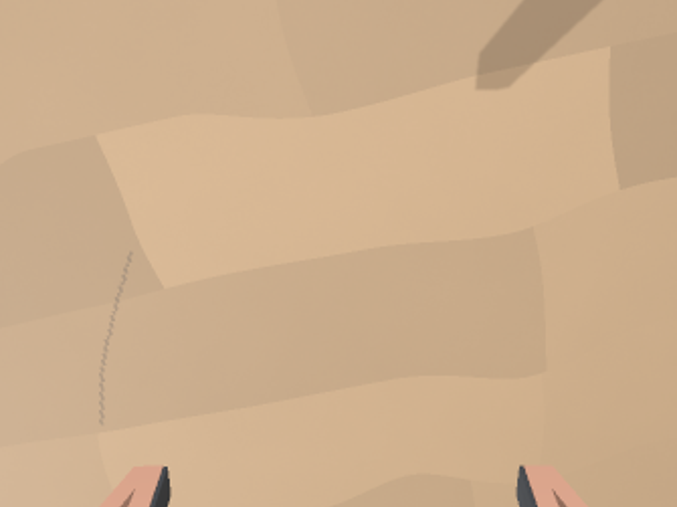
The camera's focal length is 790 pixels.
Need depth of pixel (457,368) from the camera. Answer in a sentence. The z-distance from the camera to pixel (457,368) is 180 mm.
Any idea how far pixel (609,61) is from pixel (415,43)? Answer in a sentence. The 3D distance between pixel (609,61) and pixel (415,43) comes to 39 mm.
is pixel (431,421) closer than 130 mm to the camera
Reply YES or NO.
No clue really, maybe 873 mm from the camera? NO
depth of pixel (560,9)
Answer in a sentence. Seen from the camera, pixel (560,9) lies at a depth of 155 mm.
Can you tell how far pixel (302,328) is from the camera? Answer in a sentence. The depth of pixel (302,328) is 176 mm.
